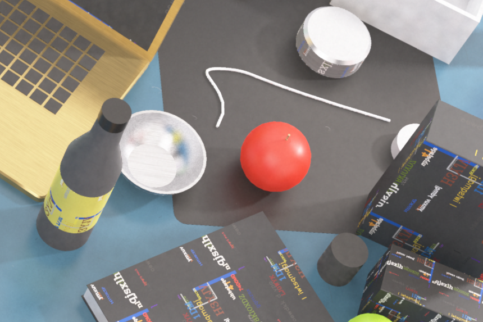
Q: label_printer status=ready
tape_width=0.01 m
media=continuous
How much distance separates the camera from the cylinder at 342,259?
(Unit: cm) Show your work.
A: Actual size ≈ 4.1 cm
Edge pixels: (327, 247), (357, 271)
Size in pixels = √((357 − 327)² + (271 − 247)²) = 38 px
Focal length ≈ 1760 px
Distance from the camera = focal length × actual size / size in pixels = 1760 × 4.1 / 38 = 189.9 cm
